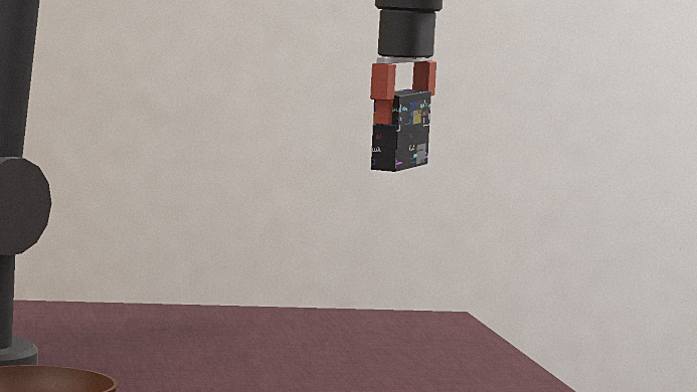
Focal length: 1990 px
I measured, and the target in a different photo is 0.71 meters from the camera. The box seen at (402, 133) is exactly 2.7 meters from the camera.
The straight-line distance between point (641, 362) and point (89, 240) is 1.94 meters.
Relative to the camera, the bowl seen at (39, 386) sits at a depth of 2.12 meters.
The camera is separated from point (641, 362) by 5.34 meters.
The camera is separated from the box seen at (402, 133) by 2.7 meters.
